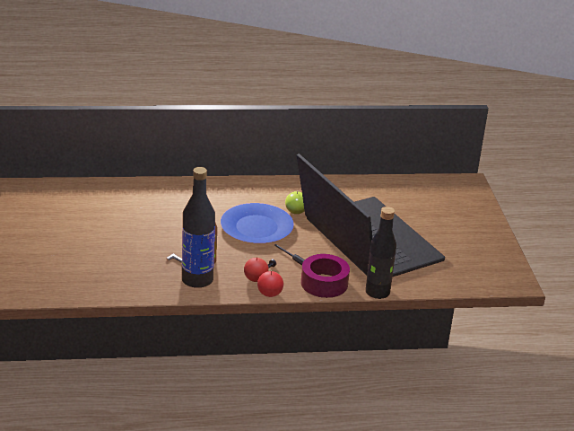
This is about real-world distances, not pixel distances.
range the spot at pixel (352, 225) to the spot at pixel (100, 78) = 2.69 m
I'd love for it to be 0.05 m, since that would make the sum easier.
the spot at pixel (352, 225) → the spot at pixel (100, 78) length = 2.69 m
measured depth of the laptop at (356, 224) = 2.8 m
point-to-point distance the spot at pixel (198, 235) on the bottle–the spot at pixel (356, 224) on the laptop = 0.38 m
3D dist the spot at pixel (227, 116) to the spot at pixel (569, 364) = 1.4 m
